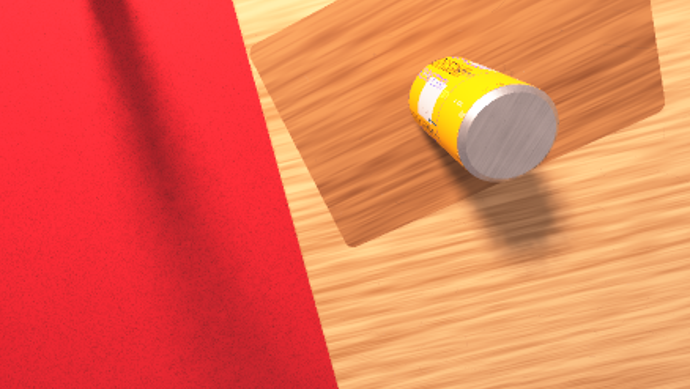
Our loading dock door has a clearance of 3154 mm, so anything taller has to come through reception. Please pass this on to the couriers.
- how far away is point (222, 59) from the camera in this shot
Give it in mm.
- 1249 mm
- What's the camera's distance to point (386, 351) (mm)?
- 550 mm
